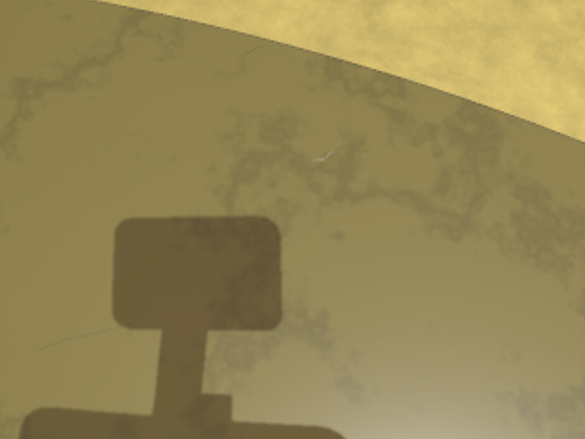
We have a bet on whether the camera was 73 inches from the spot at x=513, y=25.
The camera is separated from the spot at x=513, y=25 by 44.3 inches.
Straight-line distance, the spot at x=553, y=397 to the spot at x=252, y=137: 5.5 inches.
